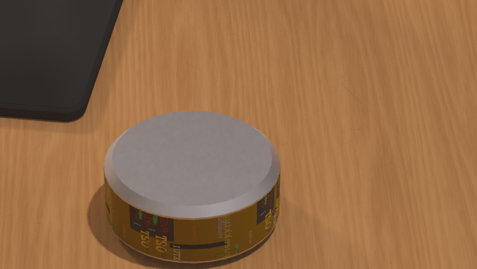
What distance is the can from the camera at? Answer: ~975 mm
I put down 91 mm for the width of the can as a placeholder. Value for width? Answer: ~83 mm
